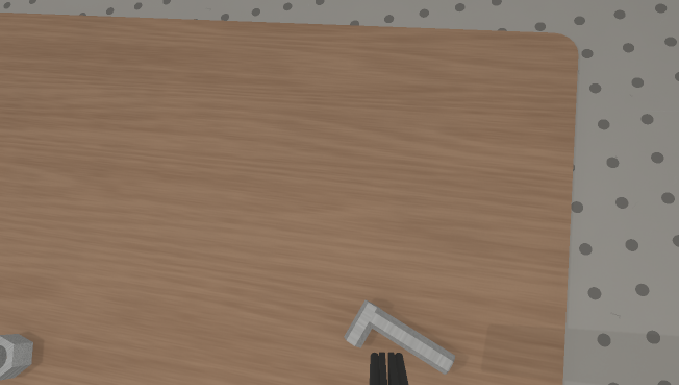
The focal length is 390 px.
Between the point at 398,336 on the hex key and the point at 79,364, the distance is 166 millimeters.
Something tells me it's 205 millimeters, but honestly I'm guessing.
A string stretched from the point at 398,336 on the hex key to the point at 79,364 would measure 166 millimeters.
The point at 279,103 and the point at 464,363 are 166 millimeters apart.
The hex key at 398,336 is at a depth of 168 millimeters.
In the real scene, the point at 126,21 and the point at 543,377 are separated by 312 millimeters, point to point.
